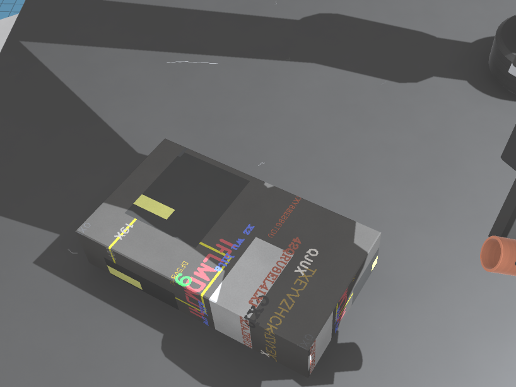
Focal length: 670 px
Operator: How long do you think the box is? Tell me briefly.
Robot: It's 179 millimetres long.
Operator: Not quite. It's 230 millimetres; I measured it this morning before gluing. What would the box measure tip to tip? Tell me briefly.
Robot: From what you told me, 230 millimetres.
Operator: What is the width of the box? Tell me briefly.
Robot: 134 millimetres
